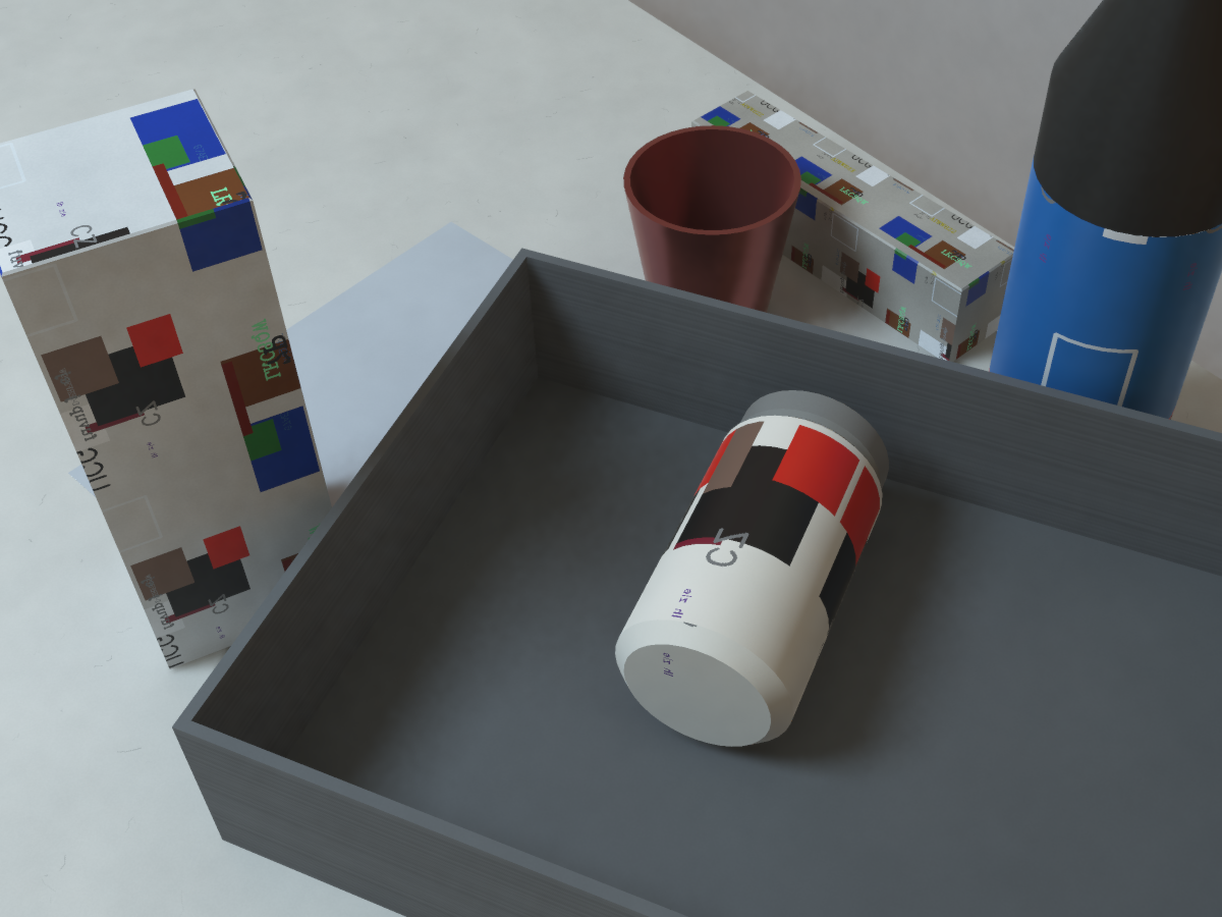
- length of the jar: 142 millimeters
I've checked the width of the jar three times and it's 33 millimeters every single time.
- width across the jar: 33 millimeters
